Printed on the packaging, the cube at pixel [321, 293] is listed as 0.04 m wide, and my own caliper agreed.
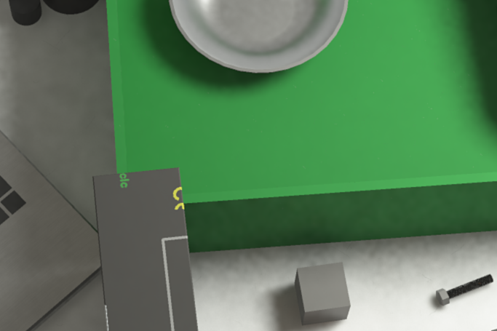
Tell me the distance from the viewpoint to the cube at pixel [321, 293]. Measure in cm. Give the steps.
Physical size ≈ 4.0 cm, as given
Opposite edges: (297, 297), (347, 290)
Size in the image = √((347 − 297)² + (297 − 290)²) = 50 px
Focal length ≈ 1620 px
Depth = focal length × physical size / size in the image = 1620 × 4.0 / 50 = 129.6 cm
